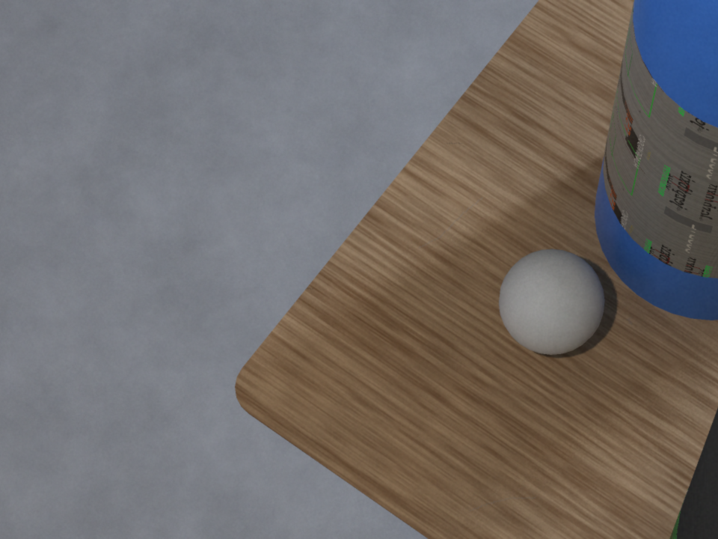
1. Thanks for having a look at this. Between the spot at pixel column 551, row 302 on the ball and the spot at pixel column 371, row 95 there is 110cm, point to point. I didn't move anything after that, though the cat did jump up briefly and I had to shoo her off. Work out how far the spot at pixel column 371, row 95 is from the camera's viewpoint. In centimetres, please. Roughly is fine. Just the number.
202
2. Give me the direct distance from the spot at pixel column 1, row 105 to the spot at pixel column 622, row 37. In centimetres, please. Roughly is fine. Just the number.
107
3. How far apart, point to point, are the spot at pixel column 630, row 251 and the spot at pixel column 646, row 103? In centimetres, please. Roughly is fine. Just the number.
11
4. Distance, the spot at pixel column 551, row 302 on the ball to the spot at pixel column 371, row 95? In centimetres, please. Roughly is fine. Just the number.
110
